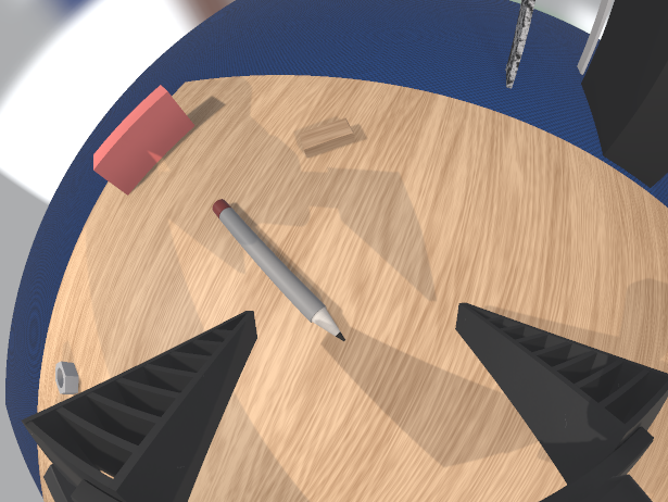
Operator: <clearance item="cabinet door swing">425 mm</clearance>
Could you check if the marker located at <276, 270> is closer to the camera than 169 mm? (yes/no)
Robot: yes
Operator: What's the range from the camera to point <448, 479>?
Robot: 90 mm
